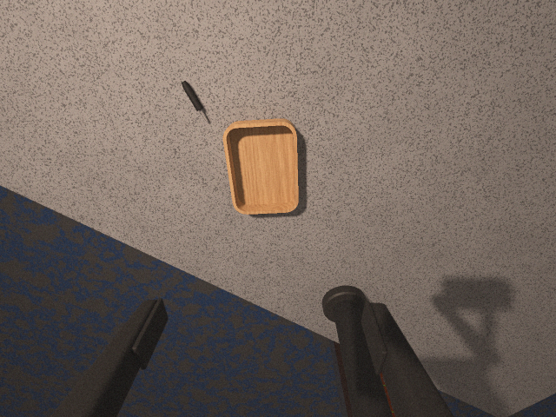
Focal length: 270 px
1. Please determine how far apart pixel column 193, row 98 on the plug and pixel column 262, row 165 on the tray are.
Around 5.3 inches.
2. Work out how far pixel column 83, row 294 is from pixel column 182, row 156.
Around 67 inches.
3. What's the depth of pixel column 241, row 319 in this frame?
Around 67.3 inches.
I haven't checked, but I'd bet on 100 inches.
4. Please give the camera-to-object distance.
Around 67.3 inches.
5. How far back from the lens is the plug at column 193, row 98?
Around 14.5 inches.
